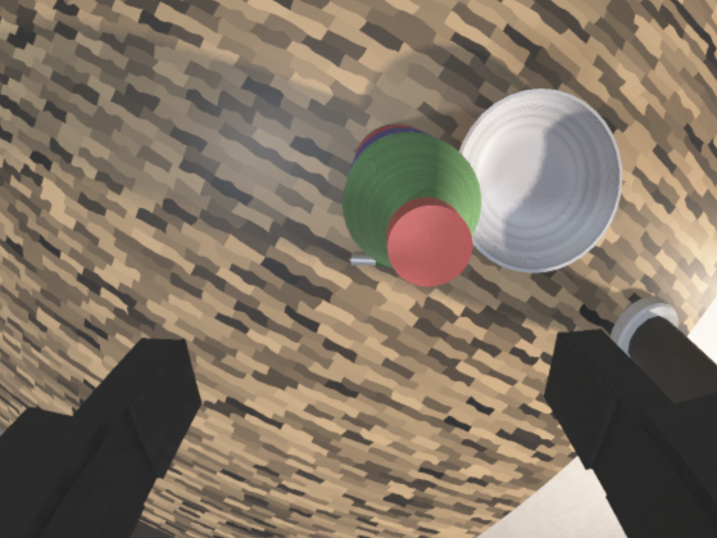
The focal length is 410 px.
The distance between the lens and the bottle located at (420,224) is 5.4 inches.
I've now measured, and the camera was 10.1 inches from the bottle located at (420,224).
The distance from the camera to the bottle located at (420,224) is 10.1 inches.
